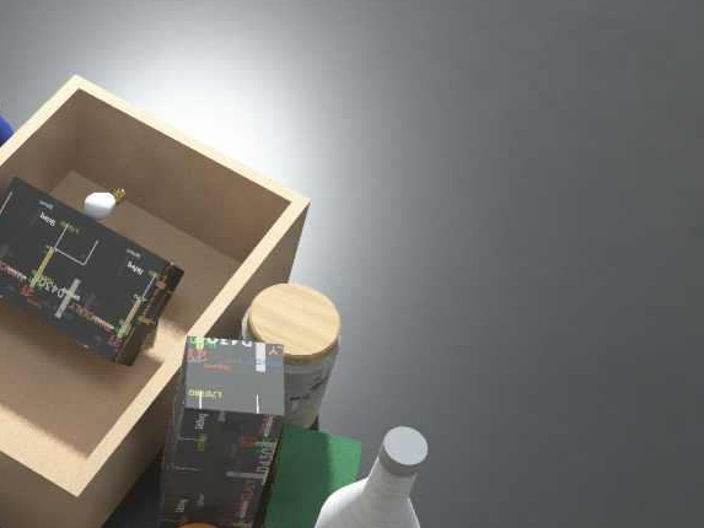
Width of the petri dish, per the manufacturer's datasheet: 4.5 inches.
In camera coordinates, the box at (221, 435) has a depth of 45.9 inches.
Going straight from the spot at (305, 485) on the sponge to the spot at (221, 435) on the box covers 6.4 inches.
